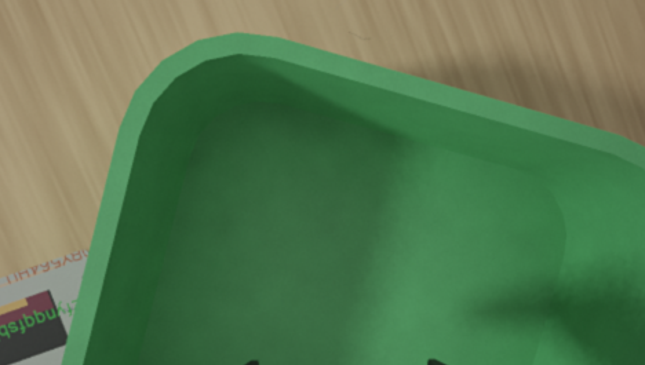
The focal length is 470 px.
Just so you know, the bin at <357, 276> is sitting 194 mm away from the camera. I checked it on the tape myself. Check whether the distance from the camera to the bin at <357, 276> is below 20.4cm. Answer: yes
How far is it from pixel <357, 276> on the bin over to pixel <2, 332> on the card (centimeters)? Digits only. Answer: 14.9
